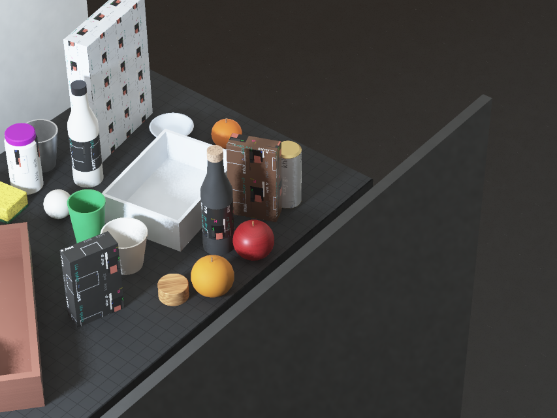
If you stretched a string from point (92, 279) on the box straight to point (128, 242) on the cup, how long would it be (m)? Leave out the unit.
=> 0.2
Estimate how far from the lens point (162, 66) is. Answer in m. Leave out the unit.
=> 5.14
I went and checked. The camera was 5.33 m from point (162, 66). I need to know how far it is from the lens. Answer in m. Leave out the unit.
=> 5.33
